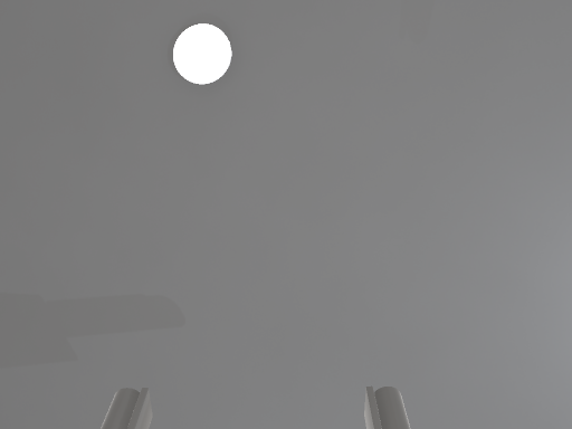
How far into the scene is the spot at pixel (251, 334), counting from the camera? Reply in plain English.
The camera depth at the spot at pixel (251, 334) is 22.1 cm.

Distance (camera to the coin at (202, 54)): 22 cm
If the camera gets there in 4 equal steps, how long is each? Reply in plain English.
Going by the figure you gave, it's 5.5 cm.

